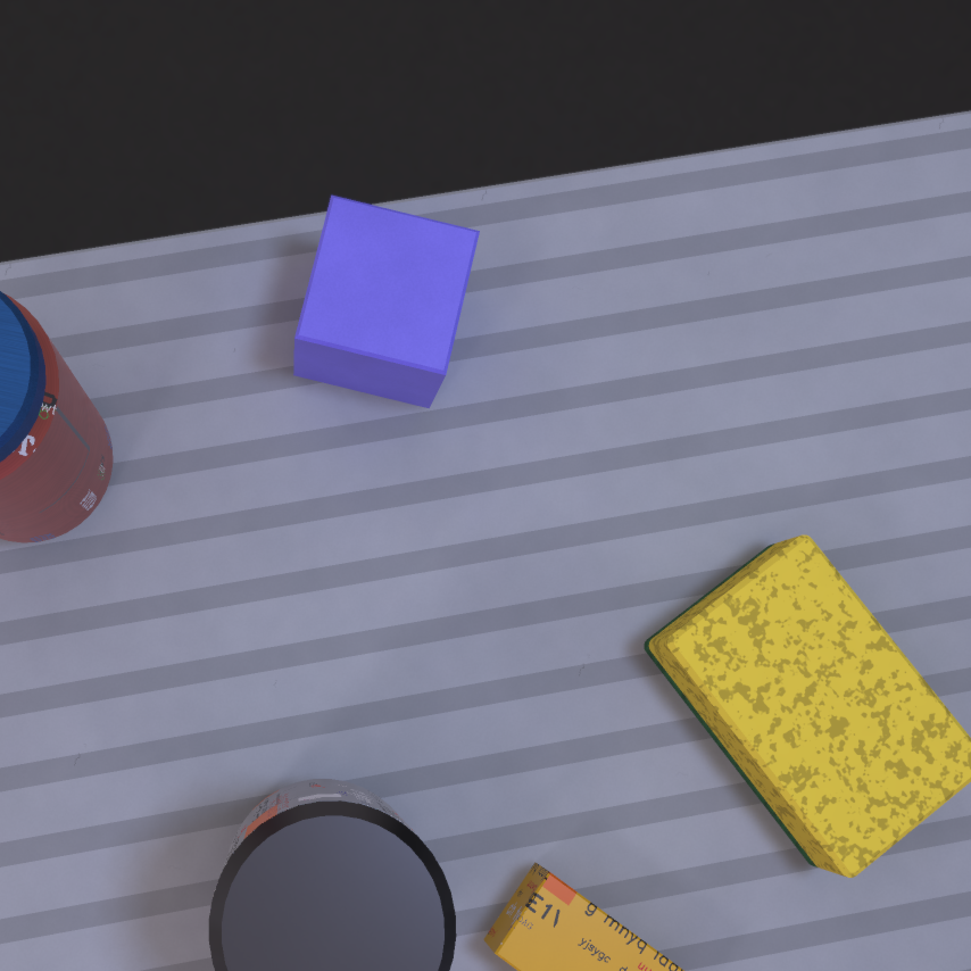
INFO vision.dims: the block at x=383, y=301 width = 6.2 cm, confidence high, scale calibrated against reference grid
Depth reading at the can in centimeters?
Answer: 41.6
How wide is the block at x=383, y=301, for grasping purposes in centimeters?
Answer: 6.2
